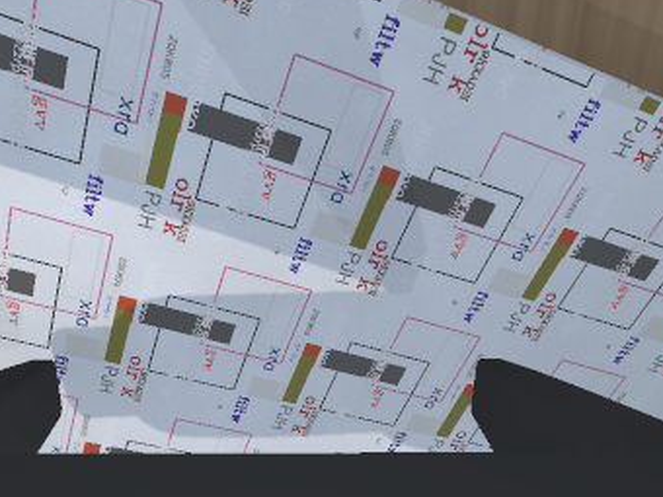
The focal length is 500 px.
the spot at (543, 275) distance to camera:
14 centimetres.
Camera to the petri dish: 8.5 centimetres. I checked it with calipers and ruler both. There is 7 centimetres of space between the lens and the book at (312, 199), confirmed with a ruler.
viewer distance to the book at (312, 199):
7 centimetres.
